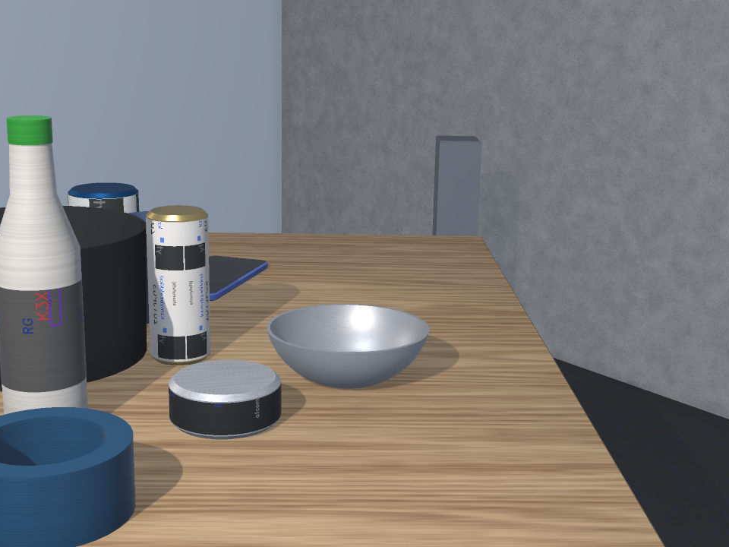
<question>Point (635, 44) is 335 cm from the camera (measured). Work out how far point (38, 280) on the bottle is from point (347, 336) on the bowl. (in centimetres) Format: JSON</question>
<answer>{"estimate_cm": 31}</answer>
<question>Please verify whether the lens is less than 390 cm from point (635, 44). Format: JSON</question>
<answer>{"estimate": true}</answer>
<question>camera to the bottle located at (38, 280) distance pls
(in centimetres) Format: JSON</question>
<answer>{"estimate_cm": 75}</answer>
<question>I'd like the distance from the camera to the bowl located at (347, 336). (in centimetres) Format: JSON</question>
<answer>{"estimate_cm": 97}</answer>
